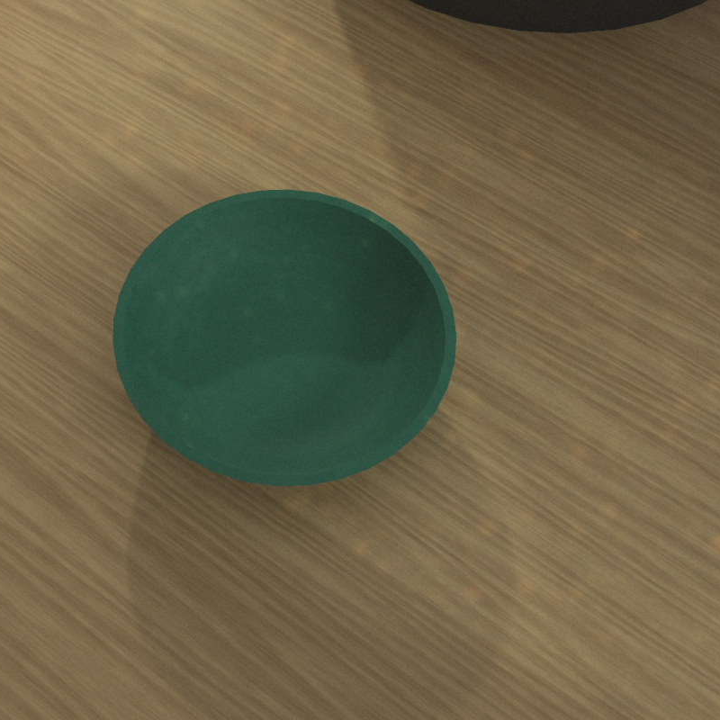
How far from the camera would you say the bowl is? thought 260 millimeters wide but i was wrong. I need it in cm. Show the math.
Physical size ≈ 9.5 cm
Endpoints: (113, 337), (455, 337)
Size in the image = 455 - 113 = 342 px
Focal length ≈ 1090 px
Distance from the camera = focal length × physical size / size in the image = 1090 × 9.5 / 342 = 30.3 cm
